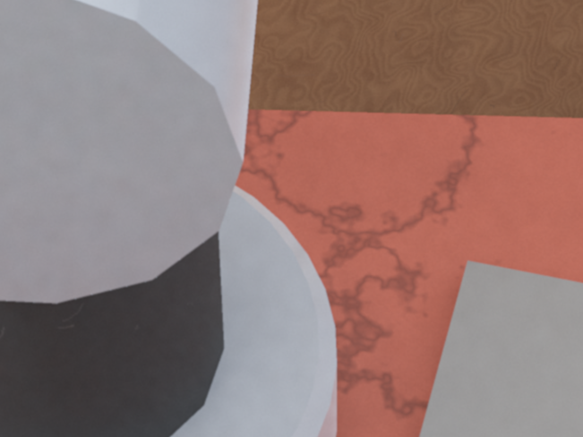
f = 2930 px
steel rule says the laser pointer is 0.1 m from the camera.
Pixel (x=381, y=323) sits 0.71 m from the camera.
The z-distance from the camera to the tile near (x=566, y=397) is 0.69 m.
